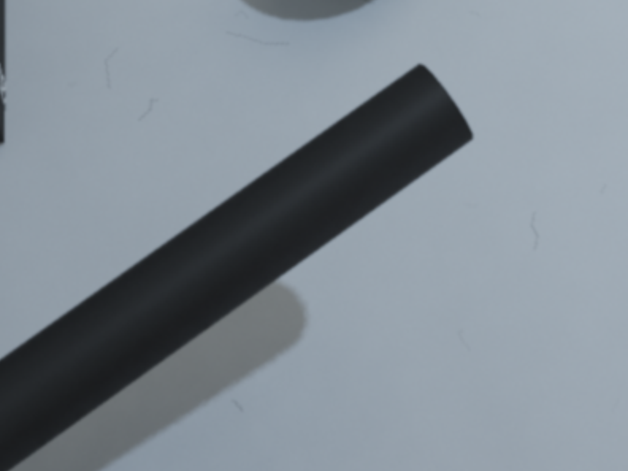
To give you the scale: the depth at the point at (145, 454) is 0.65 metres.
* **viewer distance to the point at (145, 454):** 0.65 metres
